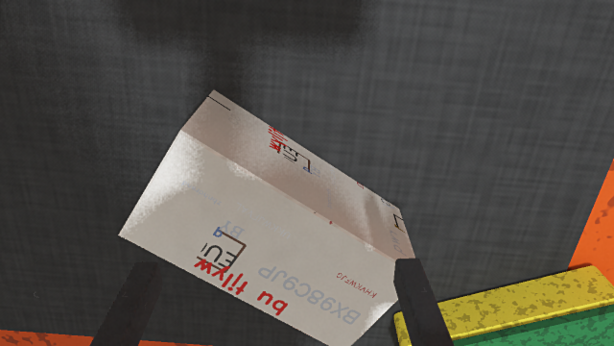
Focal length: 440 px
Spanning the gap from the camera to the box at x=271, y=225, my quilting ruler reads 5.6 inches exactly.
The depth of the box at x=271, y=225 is 5.6 inches.
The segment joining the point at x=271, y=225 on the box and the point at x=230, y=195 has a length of 0.7 inches.
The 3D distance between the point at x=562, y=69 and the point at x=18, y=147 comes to 8.7 inches.
